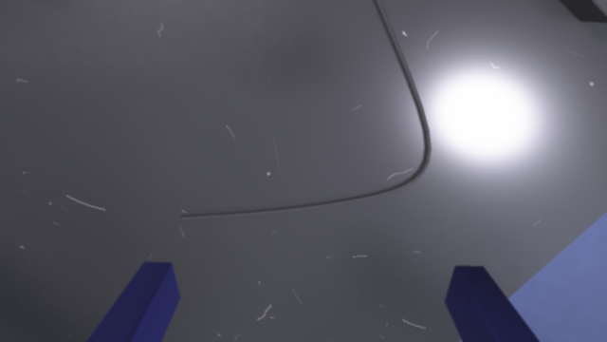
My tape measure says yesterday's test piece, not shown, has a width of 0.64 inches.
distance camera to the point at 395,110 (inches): 8.9
